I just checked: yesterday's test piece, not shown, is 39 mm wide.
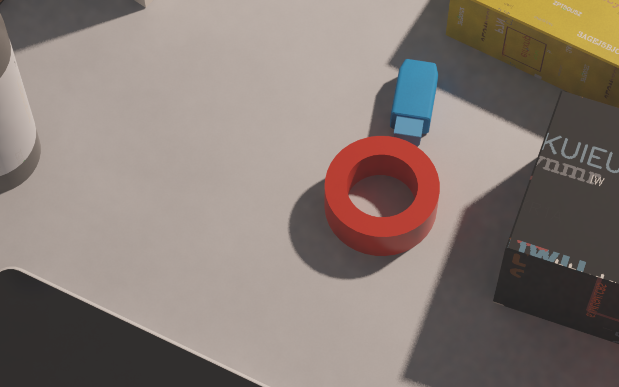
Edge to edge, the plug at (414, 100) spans 19 mm.
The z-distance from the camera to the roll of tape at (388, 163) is 727 mm.
